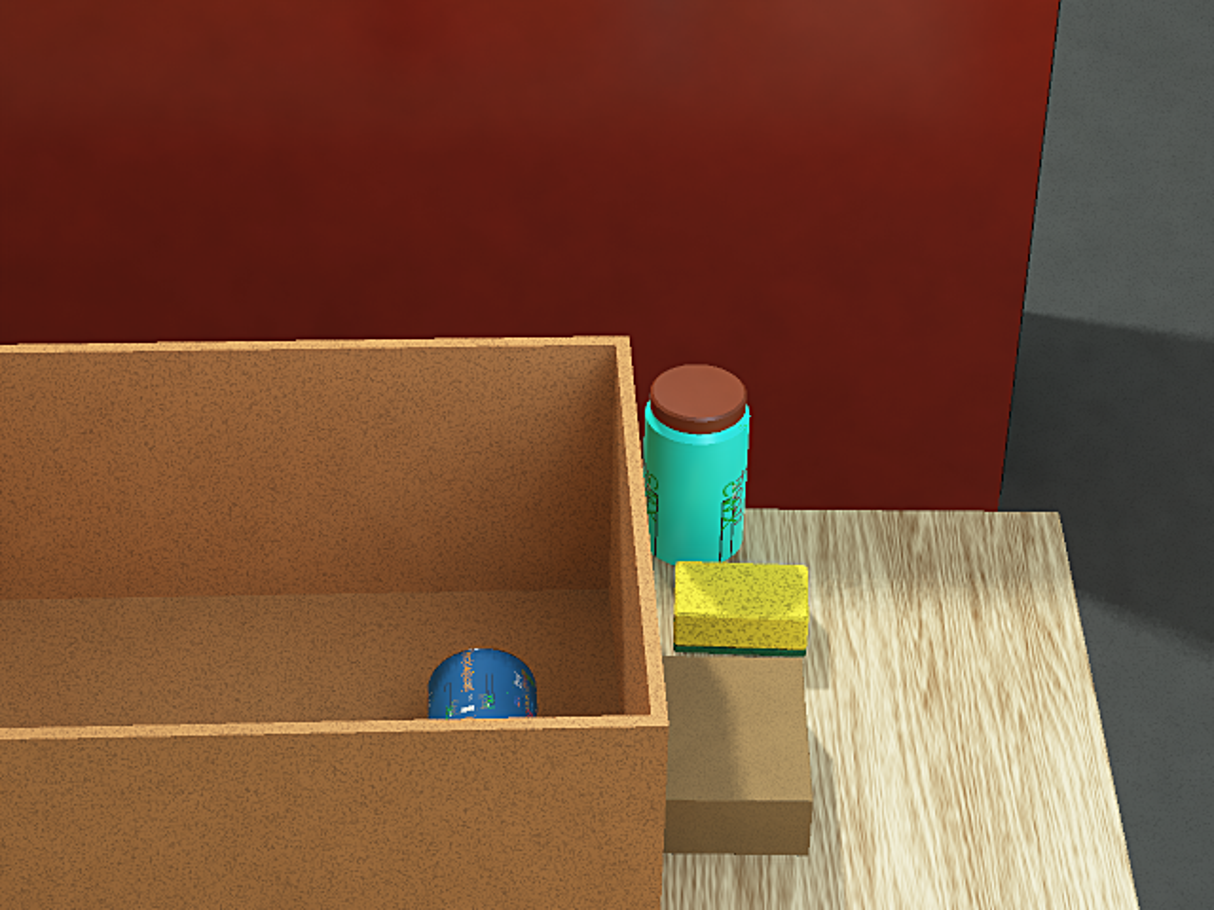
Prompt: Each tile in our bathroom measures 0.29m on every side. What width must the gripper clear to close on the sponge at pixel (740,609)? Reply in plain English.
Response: For the sponge at pixel (740,609), the width is 0.07m.

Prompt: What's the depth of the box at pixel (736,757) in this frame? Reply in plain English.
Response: The distance between the lens and the box at pixel (736,757) is 2.08m.

